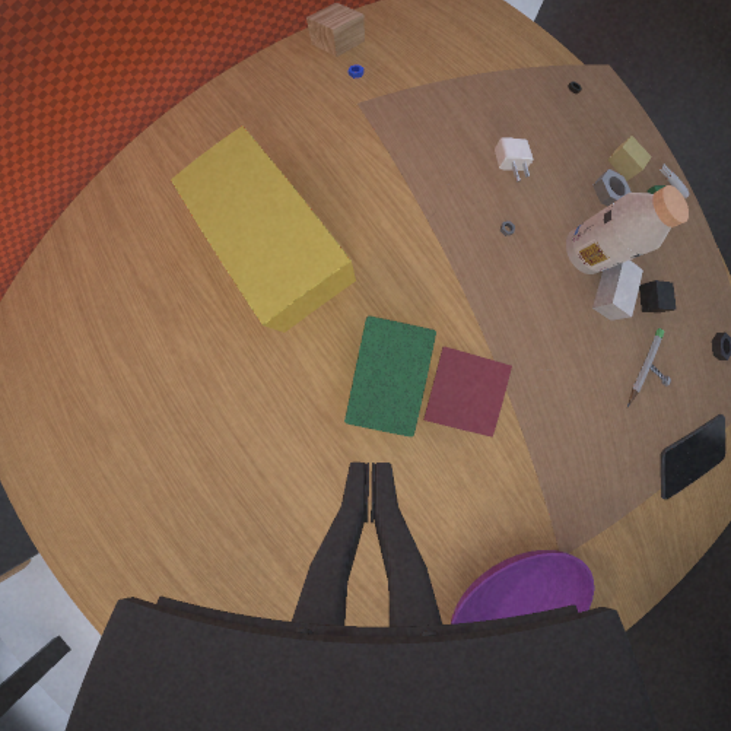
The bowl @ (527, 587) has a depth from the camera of 12.2 in.
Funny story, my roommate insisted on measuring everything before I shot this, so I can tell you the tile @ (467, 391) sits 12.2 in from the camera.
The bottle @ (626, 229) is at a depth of 8.3 in.
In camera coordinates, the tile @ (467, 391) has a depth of 12.2 in.
